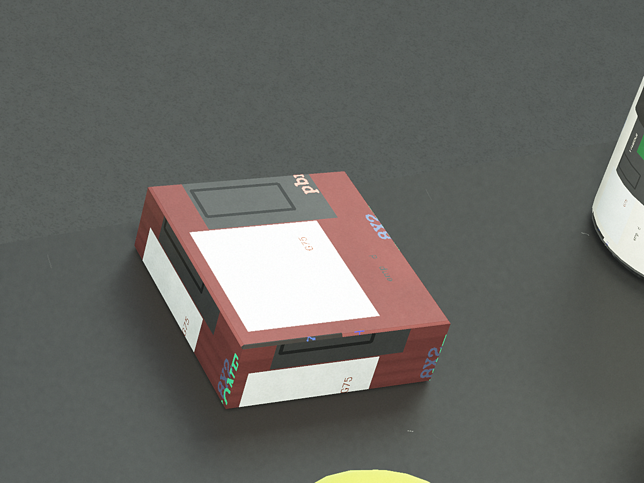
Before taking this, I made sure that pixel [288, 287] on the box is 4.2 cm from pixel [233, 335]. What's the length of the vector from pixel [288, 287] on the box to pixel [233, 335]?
4.2 cm

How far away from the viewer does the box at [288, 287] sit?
84.3 cm

